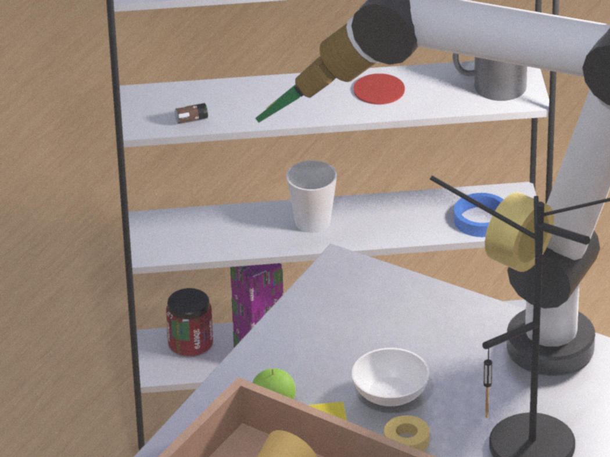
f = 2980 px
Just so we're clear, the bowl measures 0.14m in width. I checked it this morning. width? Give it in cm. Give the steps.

Actual size = 14.0 cm, as given
There's nothing to calculate: the width is 14.0 cm.
